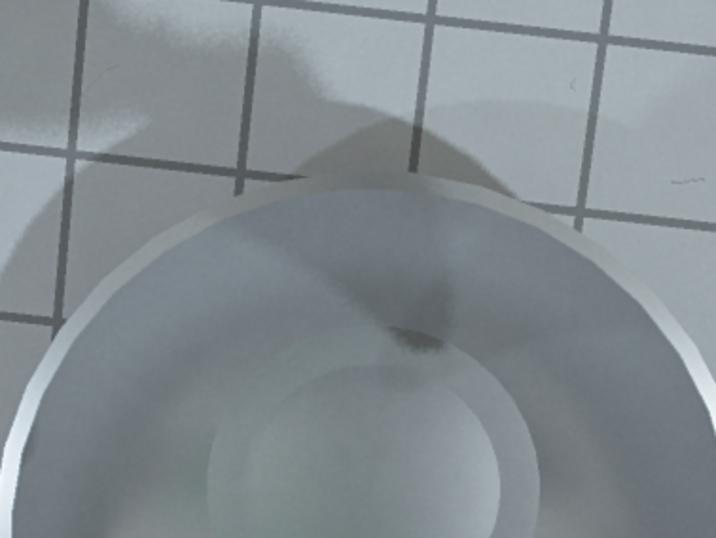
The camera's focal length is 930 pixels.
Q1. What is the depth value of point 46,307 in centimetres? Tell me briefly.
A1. 20.4 centimetres, roughly.

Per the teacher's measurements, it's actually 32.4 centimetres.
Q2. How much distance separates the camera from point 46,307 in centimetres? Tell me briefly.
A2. The camera is 32.4 centimetres from point 46,307.

